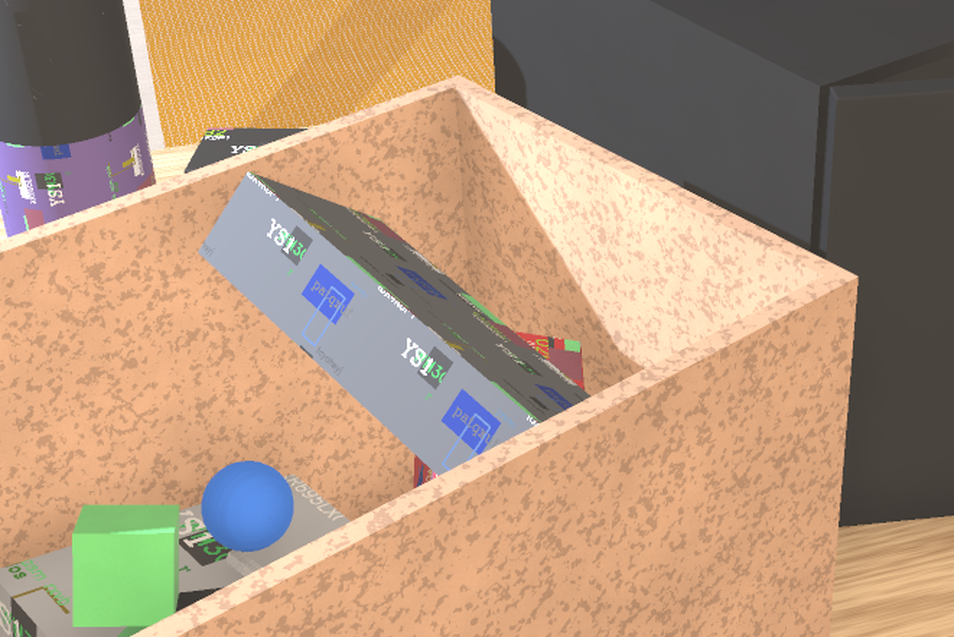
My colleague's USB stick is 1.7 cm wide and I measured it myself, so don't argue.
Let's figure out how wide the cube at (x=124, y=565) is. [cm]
Roughly 4 cm.
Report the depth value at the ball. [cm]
The camera is 72.6 cm from the ball.
